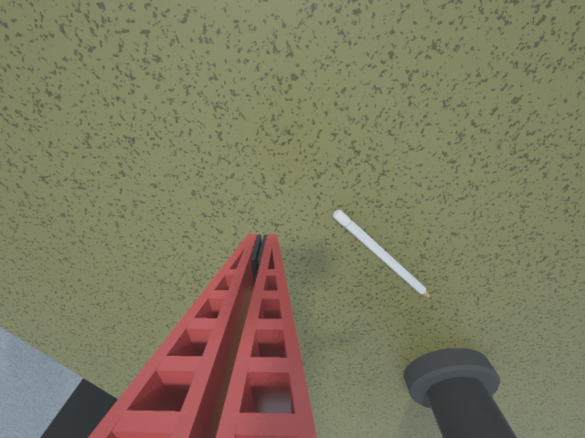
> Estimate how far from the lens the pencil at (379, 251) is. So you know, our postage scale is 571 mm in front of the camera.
179 mm
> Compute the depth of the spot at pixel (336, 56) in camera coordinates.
124 mm
